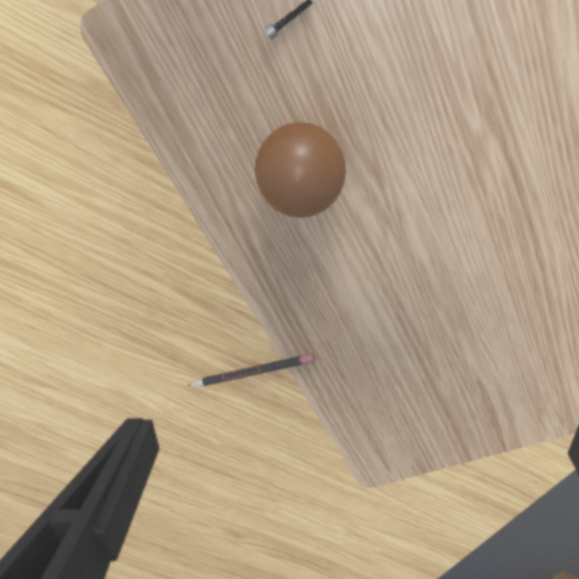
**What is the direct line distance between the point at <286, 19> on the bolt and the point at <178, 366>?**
They're about 0.286 m apart.

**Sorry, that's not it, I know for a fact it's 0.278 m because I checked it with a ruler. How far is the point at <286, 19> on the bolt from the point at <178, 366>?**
The answer is 0.278 m.

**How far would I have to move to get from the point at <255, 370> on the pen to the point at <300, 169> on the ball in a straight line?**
0.193 m

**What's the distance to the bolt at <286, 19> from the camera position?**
0.294 m from the camera.

